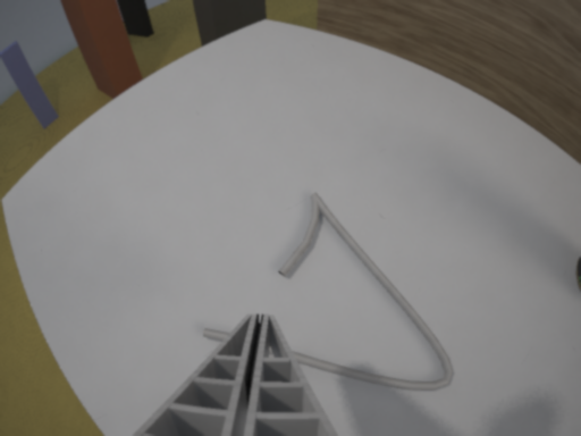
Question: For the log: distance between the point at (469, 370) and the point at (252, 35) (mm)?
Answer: about 485 millimeters

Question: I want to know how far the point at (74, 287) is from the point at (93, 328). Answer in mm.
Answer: about 40 millimeters

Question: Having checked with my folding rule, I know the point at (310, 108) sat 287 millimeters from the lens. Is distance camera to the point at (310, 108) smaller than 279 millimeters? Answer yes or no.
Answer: no

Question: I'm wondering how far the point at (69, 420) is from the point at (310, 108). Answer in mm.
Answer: about 1338 millimeters

